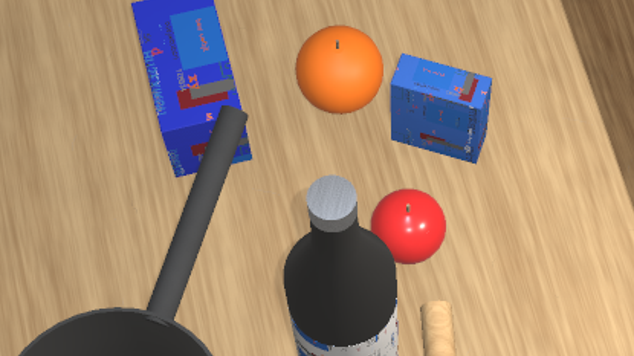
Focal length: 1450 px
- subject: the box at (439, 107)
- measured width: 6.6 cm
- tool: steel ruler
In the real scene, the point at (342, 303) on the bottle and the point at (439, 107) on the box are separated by 22.5 cm, point to point.
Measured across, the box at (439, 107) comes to 6.6 cm.
